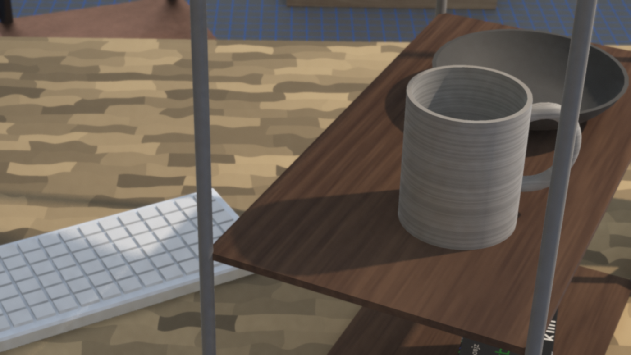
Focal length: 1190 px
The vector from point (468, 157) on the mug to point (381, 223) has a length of 82 millimeters.
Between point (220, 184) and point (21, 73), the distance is 341 millimeters.
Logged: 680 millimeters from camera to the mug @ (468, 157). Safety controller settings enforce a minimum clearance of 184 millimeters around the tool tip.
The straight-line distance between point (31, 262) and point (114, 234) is 80 millimeters.
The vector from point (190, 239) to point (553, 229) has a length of 538 millimeters.
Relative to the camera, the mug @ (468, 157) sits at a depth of 680 millimeters.
